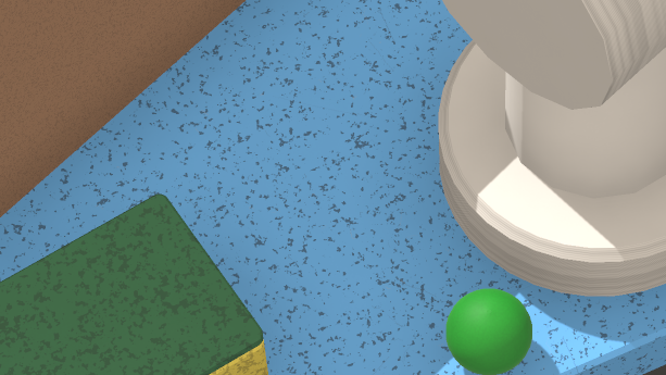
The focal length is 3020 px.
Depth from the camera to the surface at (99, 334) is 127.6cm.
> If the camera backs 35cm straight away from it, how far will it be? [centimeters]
162.6
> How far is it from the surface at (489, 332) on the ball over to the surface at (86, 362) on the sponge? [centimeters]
17.1
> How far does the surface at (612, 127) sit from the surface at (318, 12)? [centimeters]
20.4
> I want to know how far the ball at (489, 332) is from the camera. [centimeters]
128
